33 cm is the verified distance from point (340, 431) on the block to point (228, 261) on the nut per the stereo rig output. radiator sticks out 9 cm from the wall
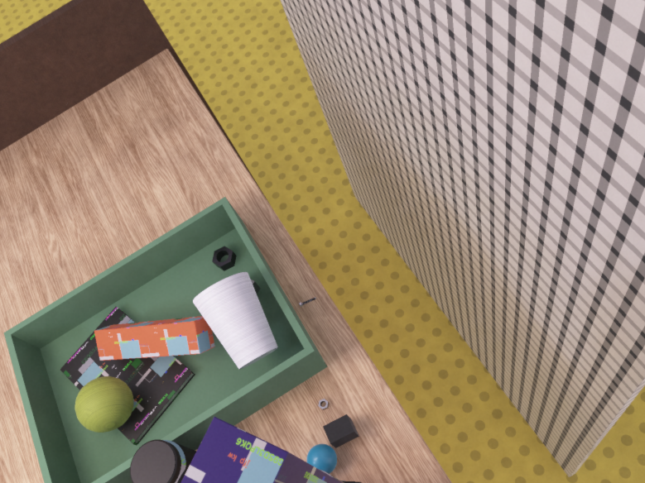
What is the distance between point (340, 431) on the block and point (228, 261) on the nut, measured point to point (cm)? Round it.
33
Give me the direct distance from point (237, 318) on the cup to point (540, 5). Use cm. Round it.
53
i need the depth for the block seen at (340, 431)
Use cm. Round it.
82
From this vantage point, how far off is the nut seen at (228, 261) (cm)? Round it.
100
